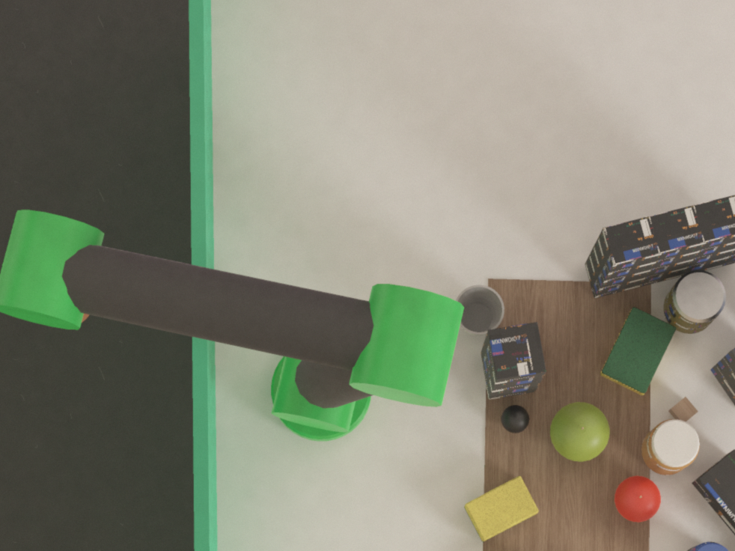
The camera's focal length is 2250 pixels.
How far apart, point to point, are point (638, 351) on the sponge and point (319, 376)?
~1.8 feet
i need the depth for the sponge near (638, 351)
Its depth is about 10.5 feet.
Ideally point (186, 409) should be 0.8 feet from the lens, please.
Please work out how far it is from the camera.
13.6 feet, roughly.
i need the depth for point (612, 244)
9.8 feet or so.
